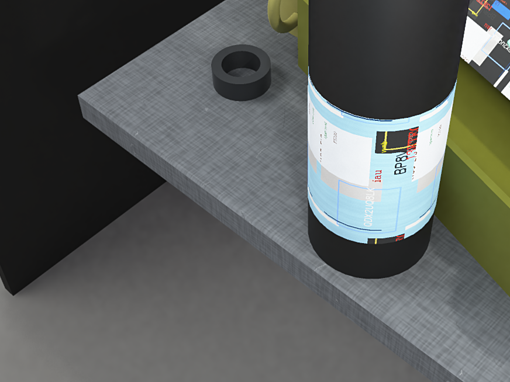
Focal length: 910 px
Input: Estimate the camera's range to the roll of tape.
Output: 29 inches
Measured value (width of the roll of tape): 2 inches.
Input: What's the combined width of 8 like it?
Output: 16 inches
